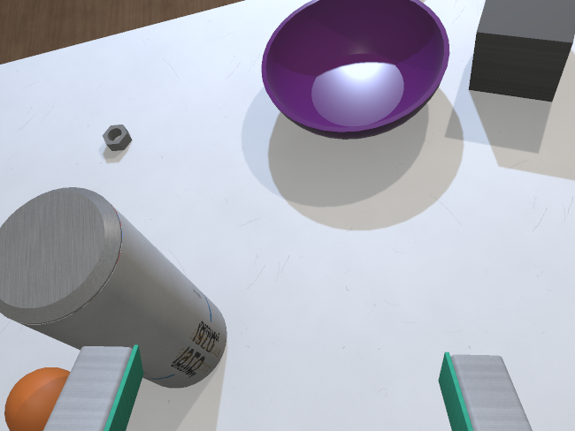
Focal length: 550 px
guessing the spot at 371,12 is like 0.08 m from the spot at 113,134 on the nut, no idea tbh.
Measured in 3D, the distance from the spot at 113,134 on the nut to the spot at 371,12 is 0.19 m.
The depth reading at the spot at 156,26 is 0.43 m.
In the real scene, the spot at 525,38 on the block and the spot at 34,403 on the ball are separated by 0.32 m, point to point.
